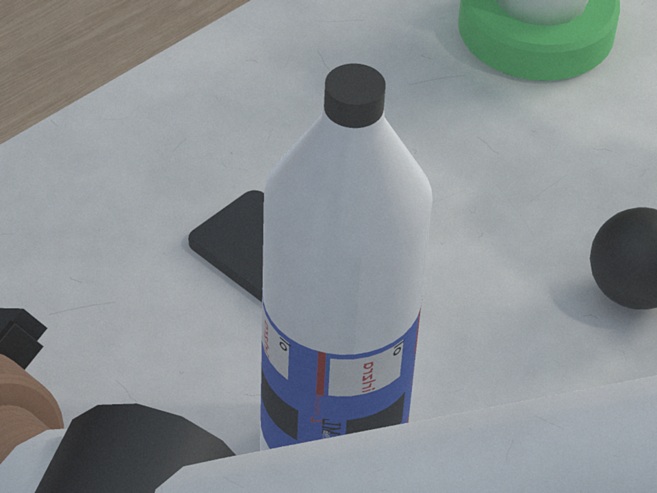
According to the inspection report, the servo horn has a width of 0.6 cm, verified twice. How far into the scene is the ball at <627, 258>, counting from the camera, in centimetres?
122 cm
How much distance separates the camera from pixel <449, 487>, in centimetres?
80 cm
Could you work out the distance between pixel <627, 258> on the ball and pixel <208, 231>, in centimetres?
28 cm
